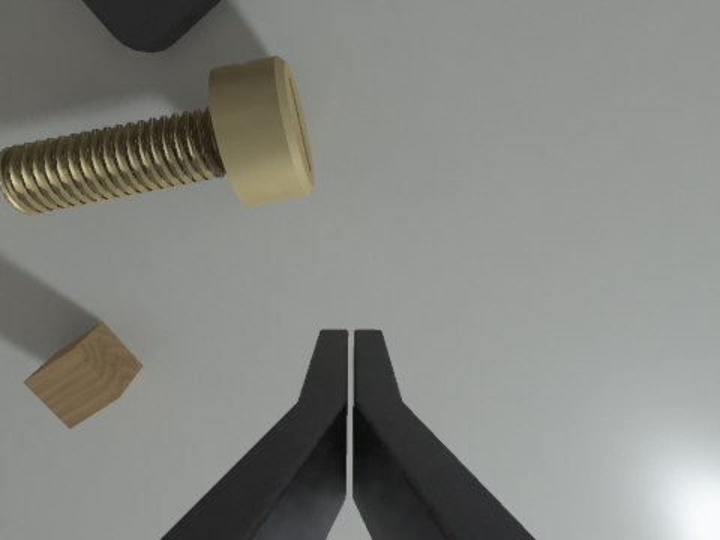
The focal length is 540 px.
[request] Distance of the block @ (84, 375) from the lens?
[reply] 173 mm
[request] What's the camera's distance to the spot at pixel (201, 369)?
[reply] 197 mm
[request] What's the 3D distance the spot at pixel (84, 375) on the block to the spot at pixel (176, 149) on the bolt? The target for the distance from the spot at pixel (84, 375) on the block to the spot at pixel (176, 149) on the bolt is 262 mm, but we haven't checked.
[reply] 81 mm
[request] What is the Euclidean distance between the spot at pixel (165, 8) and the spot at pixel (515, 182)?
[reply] 116 mm
